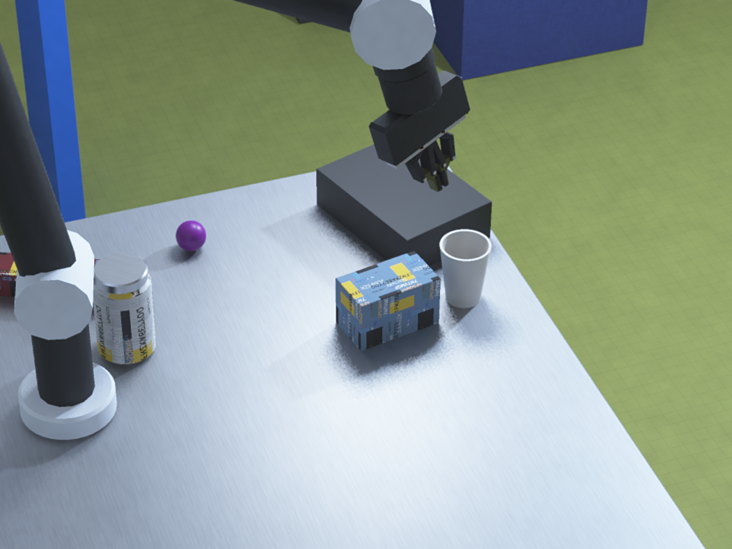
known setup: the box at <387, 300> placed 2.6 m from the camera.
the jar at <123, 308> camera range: 2.5 m
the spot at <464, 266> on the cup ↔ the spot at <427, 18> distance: 0.5 m
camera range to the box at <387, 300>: 2.6 m
